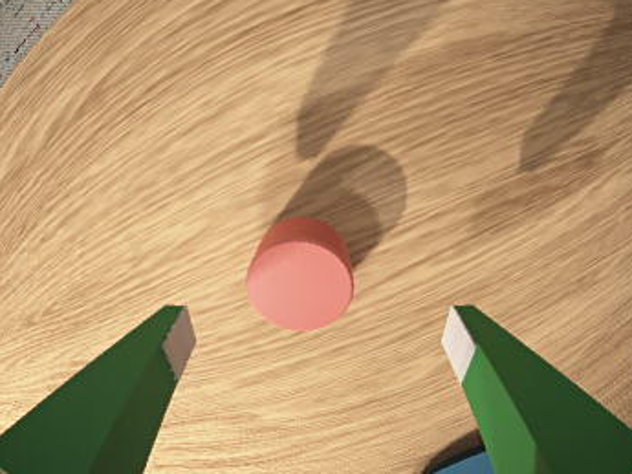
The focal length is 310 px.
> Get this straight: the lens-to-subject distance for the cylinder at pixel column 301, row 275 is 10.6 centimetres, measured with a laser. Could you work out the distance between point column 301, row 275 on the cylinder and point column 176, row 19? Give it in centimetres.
~11.2 centimetres.
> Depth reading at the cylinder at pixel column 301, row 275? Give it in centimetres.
10.6 centimetres.
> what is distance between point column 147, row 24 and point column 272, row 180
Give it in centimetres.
~8.7 centimetres.
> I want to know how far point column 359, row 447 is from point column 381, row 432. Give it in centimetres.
~2.3 centimetres.
